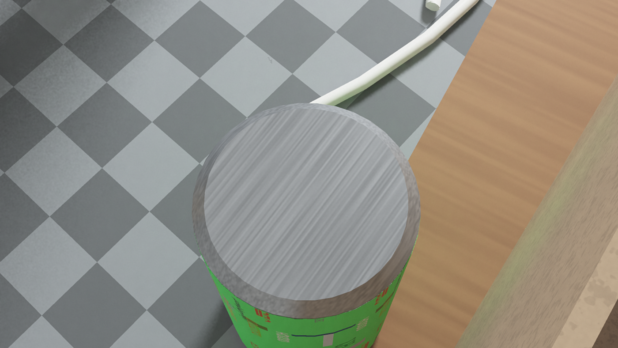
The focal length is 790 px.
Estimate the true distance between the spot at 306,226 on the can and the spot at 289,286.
Around 1.8 cm.

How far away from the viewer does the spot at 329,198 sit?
Around 22.3 cm.

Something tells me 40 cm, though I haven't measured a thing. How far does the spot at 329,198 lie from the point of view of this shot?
Around 22.3 cm.

